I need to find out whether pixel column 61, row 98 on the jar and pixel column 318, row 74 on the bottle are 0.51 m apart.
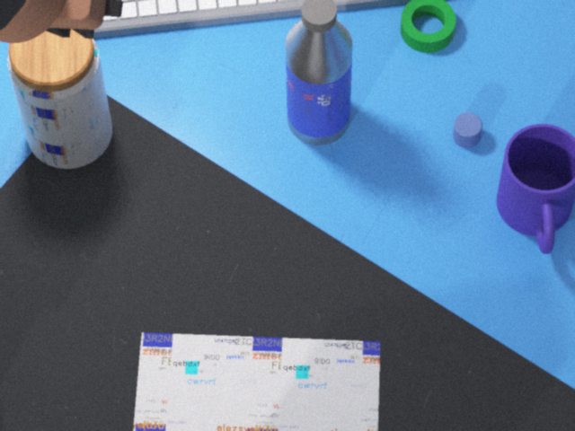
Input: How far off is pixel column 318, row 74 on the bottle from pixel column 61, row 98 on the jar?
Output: approx. 0.22 m
